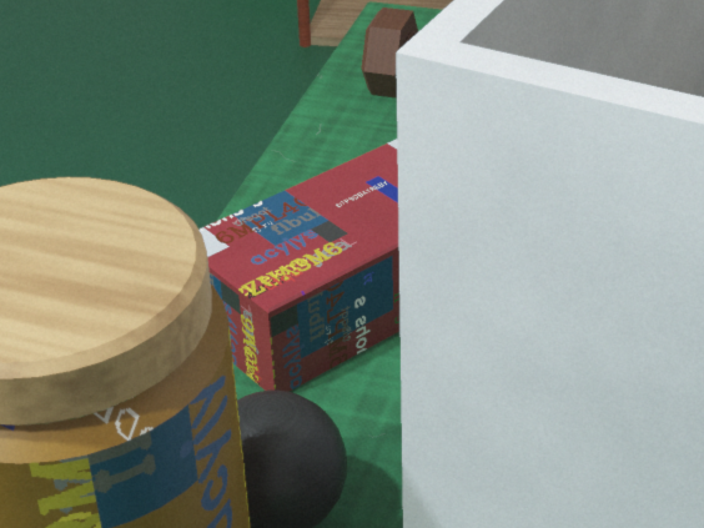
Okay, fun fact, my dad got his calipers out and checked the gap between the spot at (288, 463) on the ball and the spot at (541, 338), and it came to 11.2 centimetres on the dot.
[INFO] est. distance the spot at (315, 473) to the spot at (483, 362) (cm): 9.7
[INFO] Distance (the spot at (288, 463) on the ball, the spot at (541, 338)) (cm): 11.2
